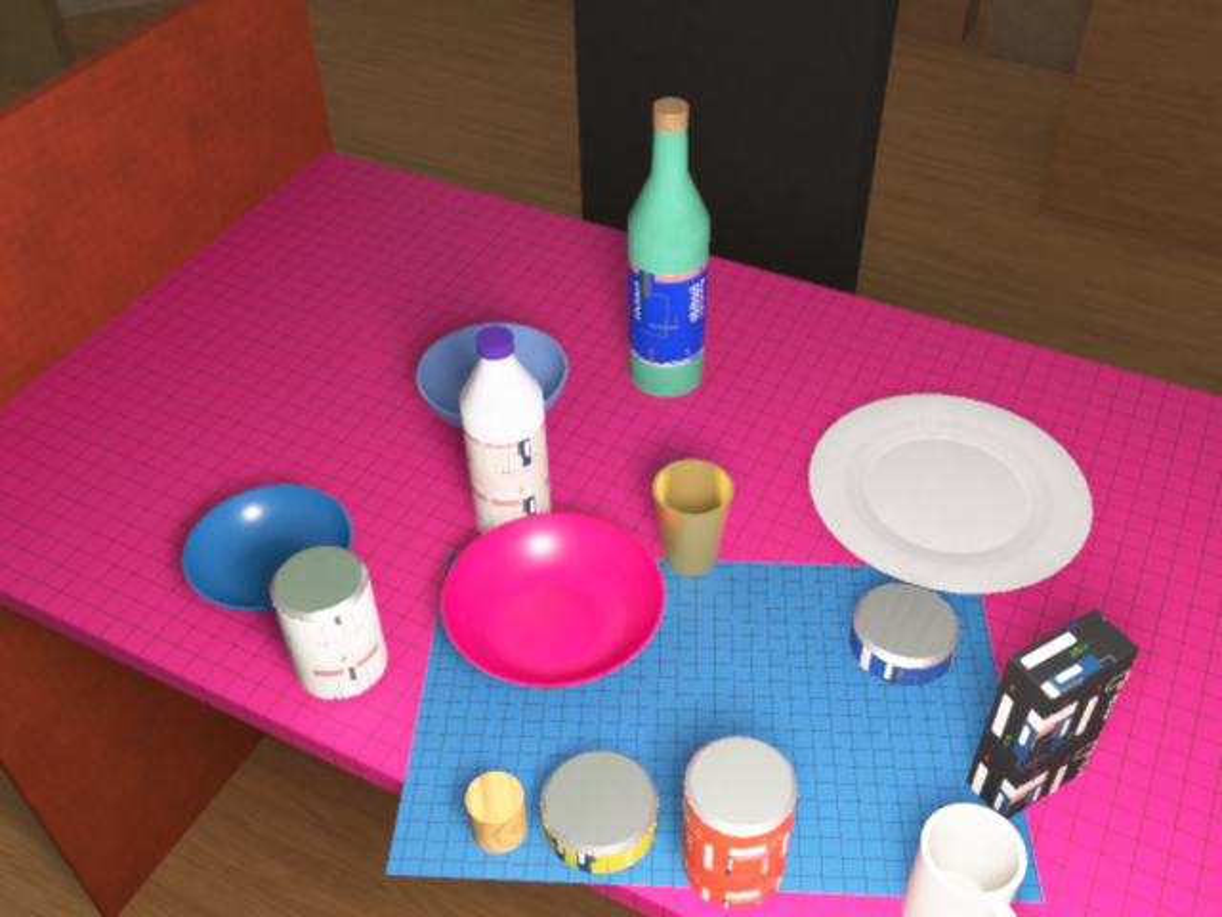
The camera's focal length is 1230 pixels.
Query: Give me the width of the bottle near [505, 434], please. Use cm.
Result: around 6.5 centimeters
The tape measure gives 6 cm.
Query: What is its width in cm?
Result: 6 centimeters
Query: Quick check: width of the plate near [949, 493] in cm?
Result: around 23.3 centimeters
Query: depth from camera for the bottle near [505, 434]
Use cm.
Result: around 93.5 centimeters
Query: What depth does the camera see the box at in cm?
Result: around 74.7 centimeters
